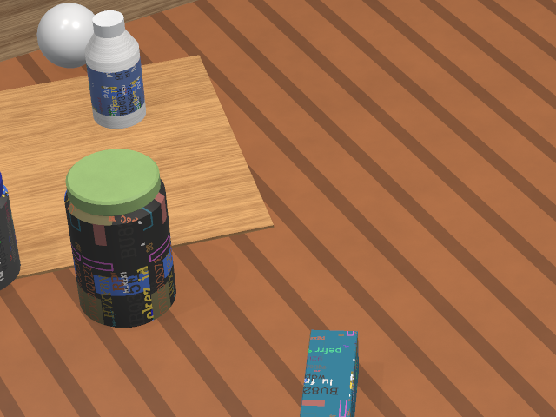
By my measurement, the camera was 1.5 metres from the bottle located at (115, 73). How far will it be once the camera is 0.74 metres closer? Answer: 0.76 metres
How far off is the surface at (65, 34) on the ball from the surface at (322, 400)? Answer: 0.53 metres
